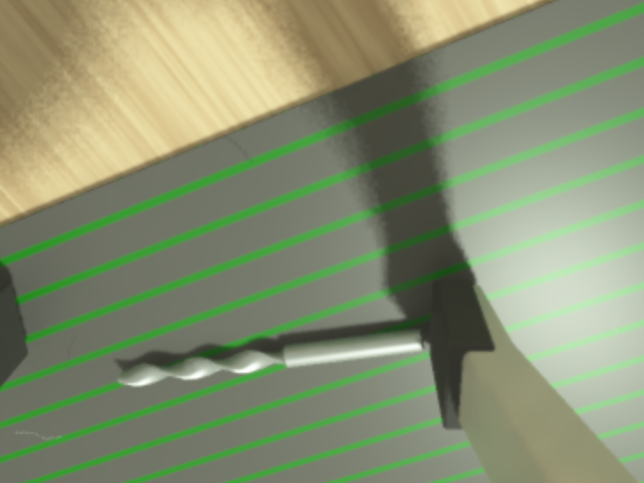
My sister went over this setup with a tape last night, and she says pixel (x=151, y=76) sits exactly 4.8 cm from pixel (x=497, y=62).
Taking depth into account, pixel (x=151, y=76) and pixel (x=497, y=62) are 4.8 cm apart.
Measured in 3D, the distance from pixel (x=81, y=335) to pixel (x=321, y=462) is 4.8 cm.
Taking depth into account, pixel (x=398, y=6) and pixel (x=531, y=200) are 3.4 cm apart.
